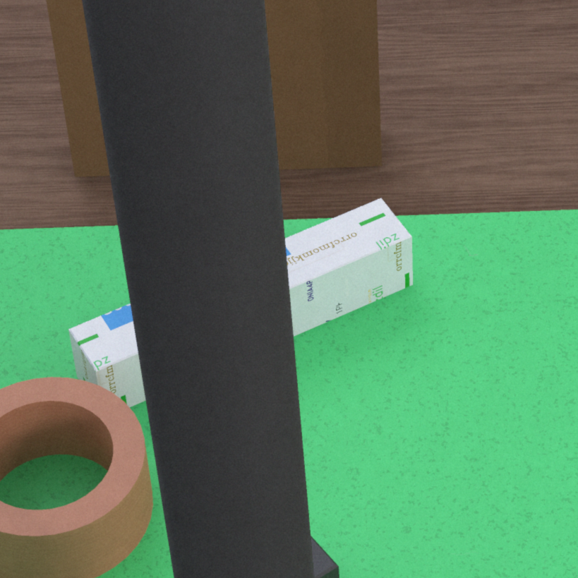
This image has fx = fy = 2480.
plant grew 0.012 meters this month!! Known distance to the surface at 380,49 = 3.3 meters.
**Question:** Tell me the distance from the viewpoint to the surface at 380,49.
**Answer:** 3.3 meters.

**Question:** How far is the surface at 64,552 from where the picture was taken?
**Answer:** 1.48 meters.

